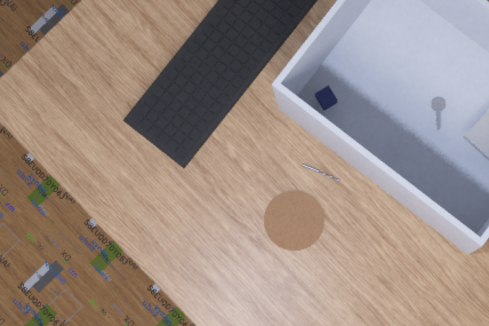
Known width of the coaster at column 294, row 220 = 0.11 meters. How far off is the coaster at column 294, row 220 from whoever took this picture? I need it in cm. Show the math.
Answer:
Actual size = 11.0 cm (your figure)
Edge pixels: (273, 241), (315, 199)
Size in pixels = √((315 - 273)² + (241 - 199)²) = 59 px
Focal length ≈ 1280 px
Distance = focal length × actual size / size in pixels = 1280 × 11.0 / 59 = 238.6 cm
